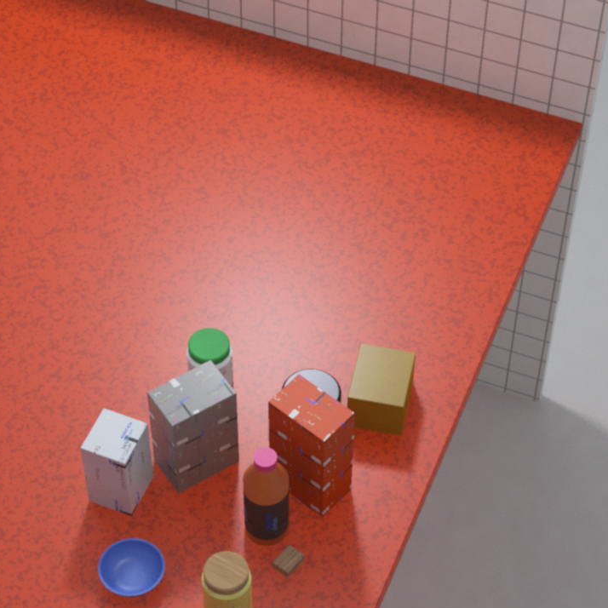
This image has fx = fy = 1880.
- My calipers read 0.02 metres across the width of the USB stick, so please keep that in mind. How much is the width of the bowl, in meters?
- 0.08 metres
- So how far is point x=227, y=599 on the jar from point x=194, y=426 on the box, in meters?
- 0.26 metres
